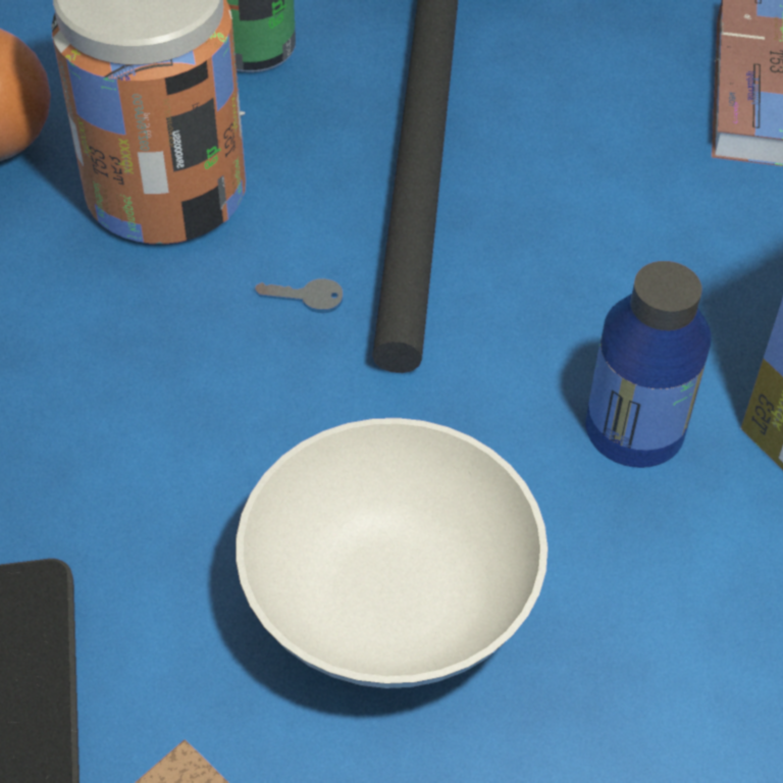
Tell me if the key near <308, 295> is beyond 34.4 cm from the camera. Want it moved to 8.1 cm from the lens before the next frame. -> yes
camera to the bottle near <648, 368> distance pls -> I'd say 69 cm.
